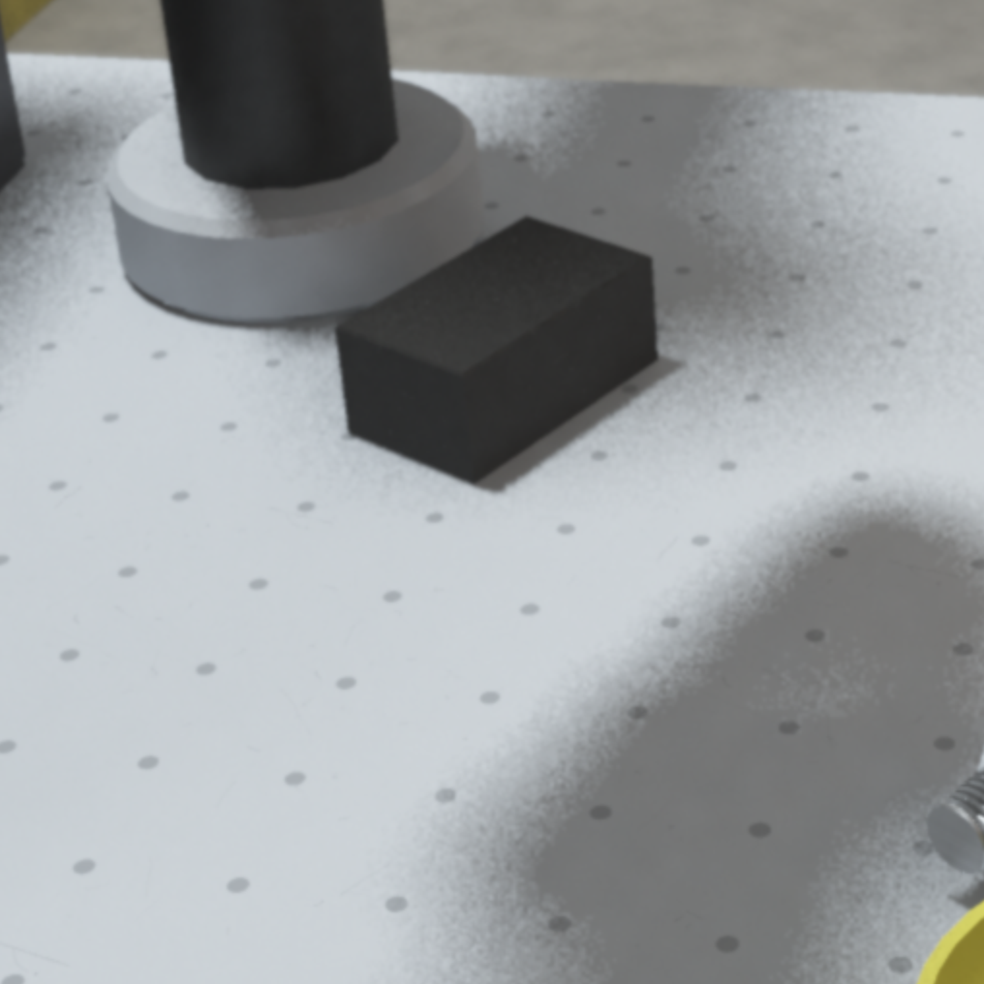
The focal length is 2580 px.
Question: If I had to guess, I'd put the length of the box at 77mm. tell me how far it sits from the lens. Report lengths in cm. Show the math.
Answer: Actual size: about 9.7 cm
Endpoints: (354, 434), (652, 261)
Size in the image = sqrt((652 - 354)^2 + (434 - 261)^2) = 345 px
Distance from the camera = focal length * actual size / size in the image = 2580 * 9.7 / 345 = 72.5 cm
